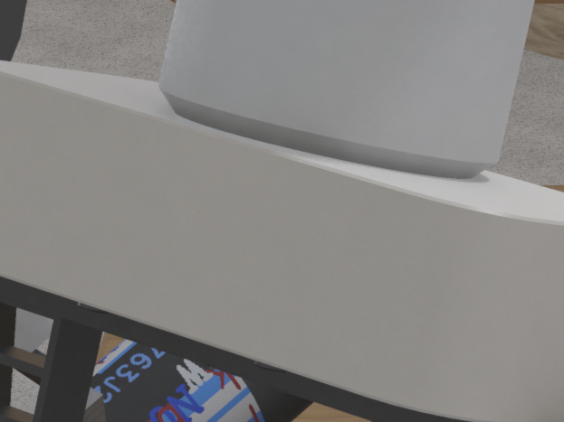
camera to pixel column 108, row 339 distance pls 256.1 centimetres.
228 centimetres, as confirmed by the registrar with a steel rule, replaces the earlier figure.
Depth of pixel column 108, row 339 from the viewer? 228 centimetres.
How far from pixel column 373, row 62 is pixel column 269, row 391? 90.2 centimetres.
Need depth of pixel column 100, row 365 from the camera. 148.5 centimetres.
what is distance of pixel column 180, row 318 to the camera 58.8 centimetres.
